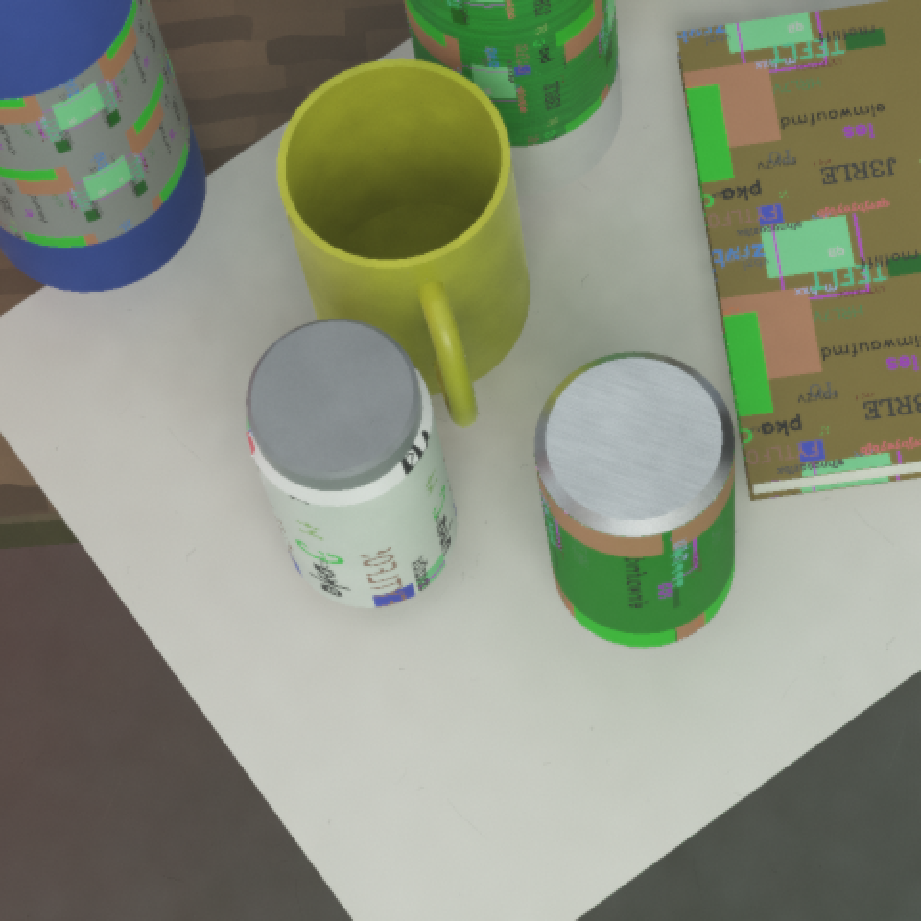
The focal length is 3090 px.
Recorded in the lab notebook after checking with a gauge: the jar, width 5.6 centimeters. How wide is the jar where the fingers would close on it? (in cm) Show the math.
Physical size ~ 5.6 cm (from the question)
So the width is 5.6 cm.
